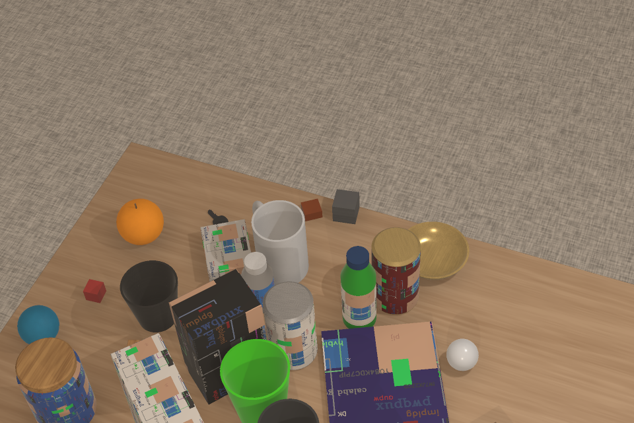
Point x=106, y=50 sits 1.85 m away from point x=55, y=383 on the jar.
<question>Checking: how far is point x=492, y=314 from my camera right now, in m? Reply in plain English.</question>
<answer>The depth is 1.6 m.</answer>
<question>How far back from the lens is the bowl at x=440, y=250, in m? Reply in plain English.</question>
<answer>Depth: 1.68 m.</answer>
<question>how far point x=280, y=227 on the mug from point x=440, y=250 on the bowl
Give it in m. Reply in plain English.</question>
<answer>0.25 m</answer>
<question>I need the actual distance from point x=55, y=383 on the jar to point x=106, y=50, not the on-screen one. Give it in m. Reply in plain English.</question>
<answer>That's given as 1.85 m.</answer>
